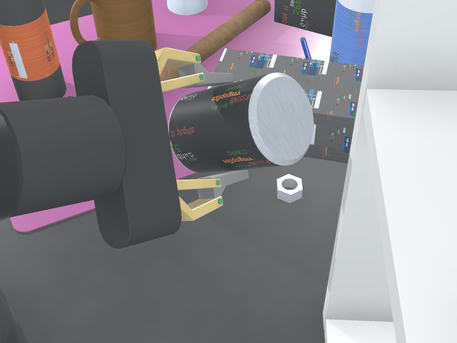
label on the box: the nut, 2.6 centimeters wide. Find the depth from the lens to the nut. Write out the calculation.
True span ≈ 2.6 cm (your figure)
Edges: (276, 188), (302, 188)
Span in pixels = 302 − 276 = 26 px
Focal length ≈ 620 px
Depth = focal length × true span ÷ span in pixels = 620 × 2.6 ÷ 26 = 62.0 cm
